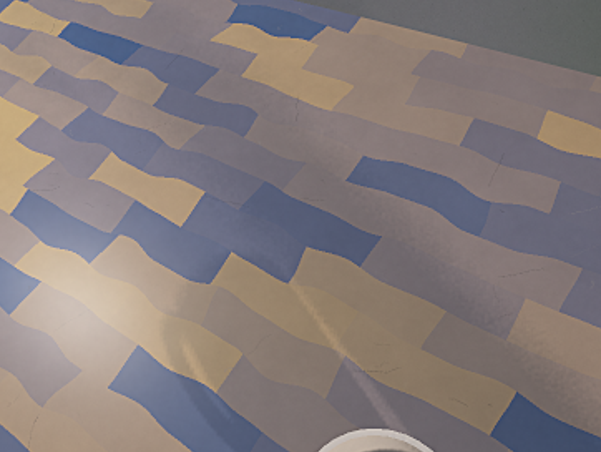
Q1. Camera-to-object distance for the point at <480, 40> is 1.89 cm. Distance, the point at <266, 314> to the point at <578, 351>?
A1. About 0.194 m

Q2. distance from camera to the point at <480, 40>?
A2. I think there's been a mix-up: it looks like 1.89 m, not 1.89 cm.

